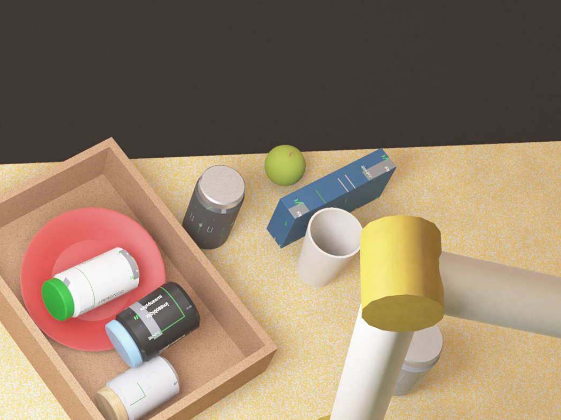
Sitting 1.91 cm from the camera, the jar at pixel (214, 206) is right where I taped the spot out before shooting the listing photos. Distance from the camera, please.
About 1.91 m, going by the photo. Is 1.91 cm a typo?

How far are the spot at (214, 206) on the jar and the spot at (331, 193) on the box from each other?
0.18 m

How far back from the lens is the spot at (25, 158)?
2.75 m

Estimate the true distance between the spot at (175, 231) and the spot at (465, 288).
0.64 m

